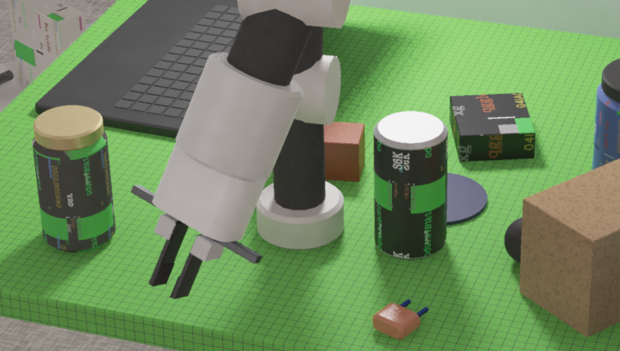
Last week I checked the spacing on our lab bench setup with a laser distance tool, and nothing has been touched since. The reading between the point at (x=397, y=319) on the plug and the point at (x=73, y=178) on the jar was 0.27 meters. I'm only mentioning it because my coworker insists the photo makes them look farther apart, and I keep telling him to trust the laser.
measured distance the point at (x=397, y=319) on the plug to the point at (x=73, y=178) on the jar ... 0.27 meters
